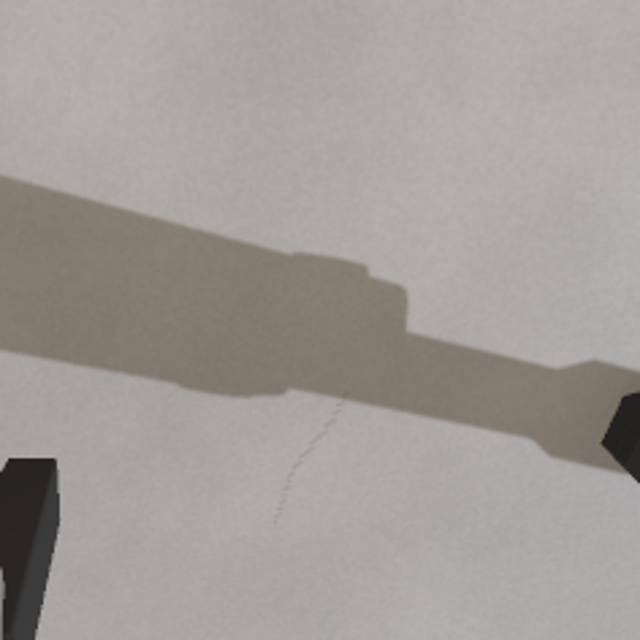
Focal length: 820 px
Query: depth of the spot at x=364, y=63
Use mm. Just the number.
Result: 99
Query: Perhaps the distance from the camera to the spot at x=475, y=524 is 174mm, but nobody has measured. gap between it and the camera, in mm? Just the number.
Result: 122
